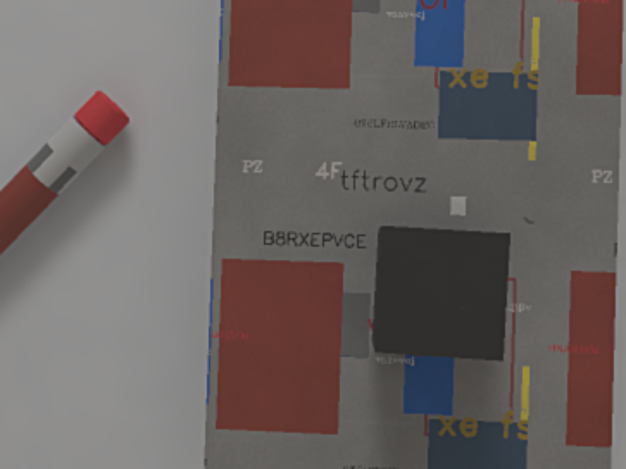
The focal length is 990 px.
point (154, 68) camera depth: 37 centimeters
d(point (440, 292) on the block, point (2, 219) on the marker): 16 centimeters
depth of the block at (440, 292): 30 centimeters
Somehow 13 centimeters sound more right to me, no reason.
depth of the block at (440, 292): 30 centimeters
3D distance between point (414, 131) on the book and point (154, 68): 10 centimeters
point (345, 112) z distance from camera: 34 centimeters
